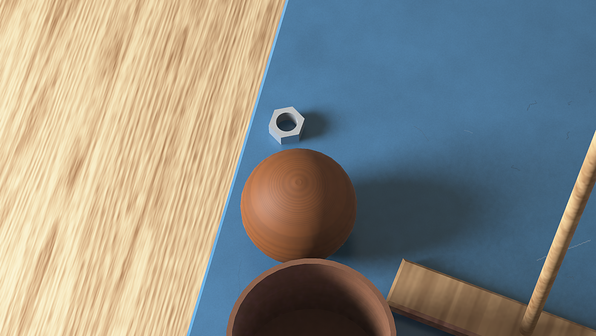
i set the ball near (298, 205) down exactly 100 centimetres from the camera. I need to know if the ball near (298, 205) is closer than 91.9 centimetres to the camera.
No.
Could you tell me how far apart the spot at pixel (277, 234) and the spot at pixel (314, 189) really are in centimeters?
3.9 centimetres.
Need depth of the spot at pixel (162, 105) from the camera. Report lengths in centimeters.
223.3 centimetres.
